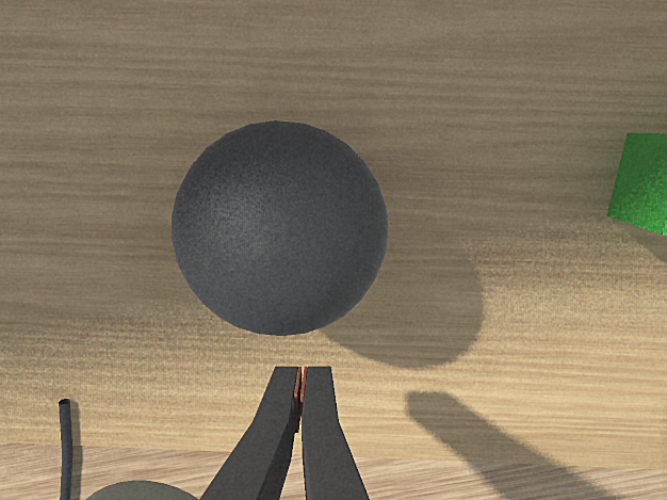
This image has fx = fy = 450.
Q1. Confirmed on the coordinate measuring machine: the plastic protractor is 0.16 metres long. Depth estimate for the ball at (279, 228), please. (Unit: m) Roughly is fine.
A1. 0.11

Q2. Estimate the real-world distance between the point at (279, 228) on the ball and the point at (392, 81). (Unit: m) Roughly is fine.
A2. 0.08

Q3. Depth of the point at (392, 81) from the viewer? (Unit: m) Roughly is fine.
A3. 0.16

